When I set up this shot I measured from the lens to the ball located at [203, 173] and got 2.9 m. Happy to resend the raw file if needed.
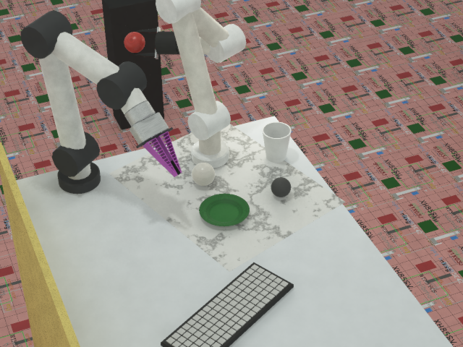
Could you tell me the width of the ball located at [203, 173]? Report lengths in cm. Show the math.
Depth = 290.0 cm (given)
Edge pixels: (192, 174), (214, 174)
Size in pixels = 214 - 192 = 22 px
Focal length ~ 1000 px
True size = depth * size in pixels / focal length = 290.0 * 22 / 1000 = 6.4 cm
